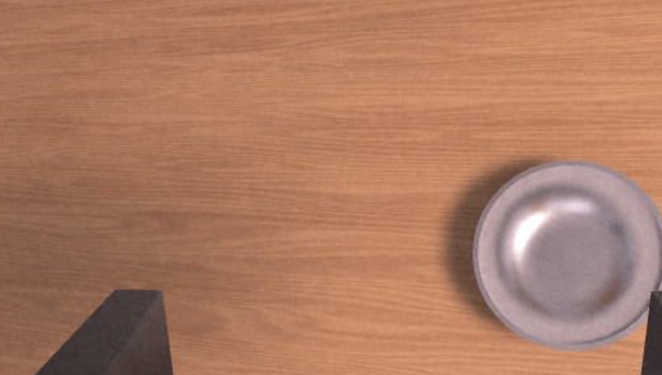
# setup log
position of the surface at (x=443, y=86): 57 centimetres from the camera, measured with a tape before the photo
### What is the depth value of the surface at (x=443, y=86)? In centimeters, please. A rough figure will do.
57 centimetres.

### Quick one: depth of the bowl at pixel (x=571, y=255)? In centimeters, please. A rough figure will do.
49 centimetres.

